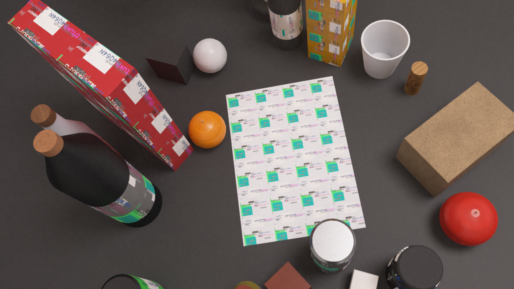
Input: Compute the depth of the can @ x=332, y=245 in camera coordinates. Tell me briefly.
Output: About 65.1 cm from the camera.
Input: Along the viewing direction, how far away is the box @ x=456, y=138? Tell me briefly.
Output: The box @ x=456, y=138 sits about 71.7 cm away.
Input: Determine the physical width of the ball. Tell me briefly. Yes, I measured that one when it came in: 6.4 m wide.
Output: Roughly 6.4 cm. The 6.4 m figure must have the wrong number or unit.
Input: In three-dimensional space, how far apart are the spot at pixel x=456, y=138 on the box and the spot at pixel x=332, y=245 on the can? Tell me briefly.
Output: 26.3 cm
